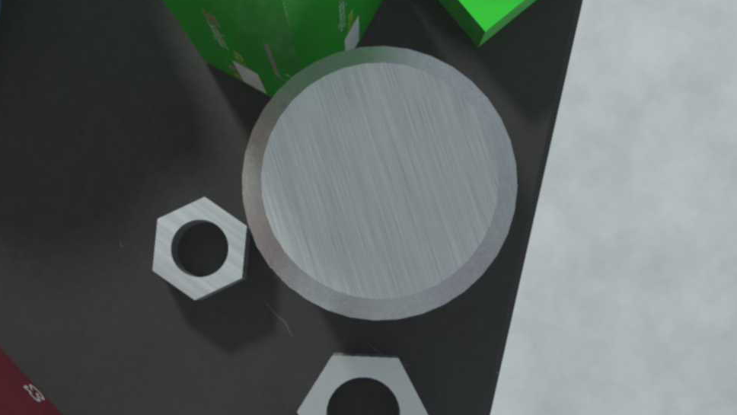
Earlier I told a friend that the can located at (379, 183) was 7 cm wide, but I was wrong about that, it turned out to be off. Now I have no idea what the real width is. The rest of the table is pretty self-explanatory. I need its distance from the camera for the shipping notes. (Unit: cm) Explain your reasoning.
Physical size ≈ 5.2 cm
Edges: (242, 183), (516, 183)
Size in pixels = 516 - 242 = 274 px
Focal length ≈ 1230 px
Distance from the camera = focal length × physical size / size in pixels = 1230 × 5.2 / 274 = 23.3 cm
